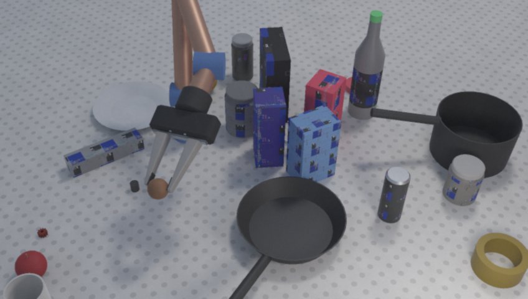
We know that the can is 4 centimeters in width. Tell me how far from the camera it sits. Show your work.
Actual size ~ 4.0 cm (from the question)
Opposite edges: (381, 192), (405, 198)
Apparent size = sqrt((405 - 381)**2 + (198 - 192)**2) = 25 px
Focal length ~ 600 px
Distance from the camera = focal length * actual size / apparent size = 600 * 4.0 / 25 = 96.0 cm
